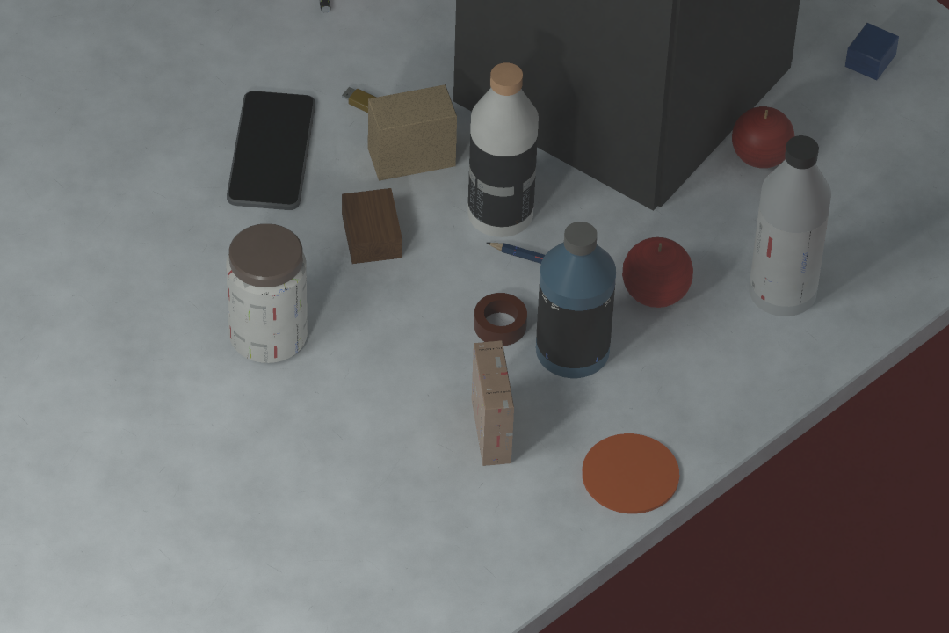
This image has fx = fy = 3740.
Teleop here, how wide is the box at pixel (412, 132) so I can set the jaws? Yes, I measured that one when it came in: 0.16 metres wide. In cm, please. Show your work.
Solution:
Real span = 16.0 cm, as given
There's nothing to calculate: the width is 16.0 cm.
